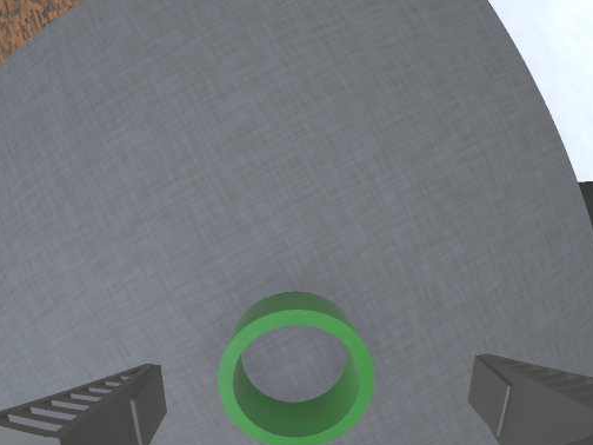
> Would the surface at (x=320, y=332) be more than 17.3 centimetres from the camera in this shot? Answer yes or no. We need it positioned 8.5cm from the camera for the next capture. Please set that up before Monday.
yes
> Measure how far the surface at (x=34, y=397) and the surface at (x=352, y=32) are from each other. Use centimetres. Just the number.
39.1
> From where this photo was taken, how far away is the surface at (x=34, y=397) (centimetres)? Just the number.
25.9
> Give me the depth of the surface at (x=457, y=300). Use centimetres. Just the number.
26.6
